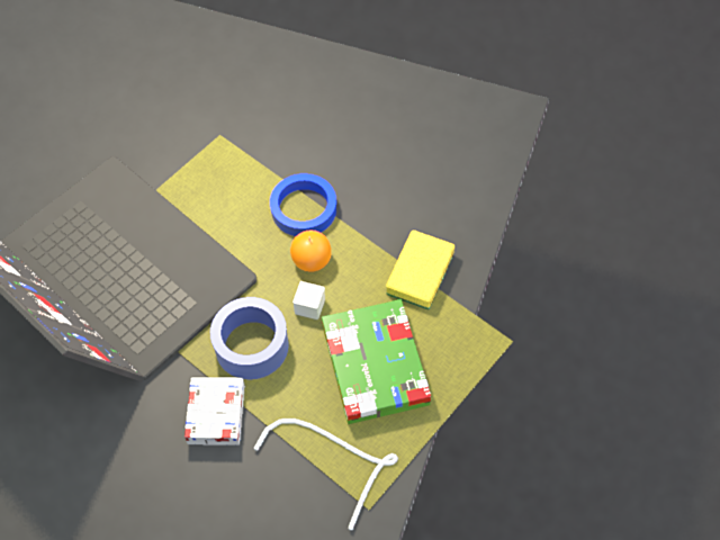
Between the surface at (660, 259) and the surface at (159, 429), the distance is 1.43 m.
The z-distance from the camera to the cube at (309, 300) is 1.37 m.
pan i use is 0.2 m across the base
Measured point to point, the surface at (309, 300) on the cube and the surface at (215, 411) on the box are 0.2 m apart.
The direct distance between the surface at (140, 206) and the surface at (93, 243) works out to 0.09 m.
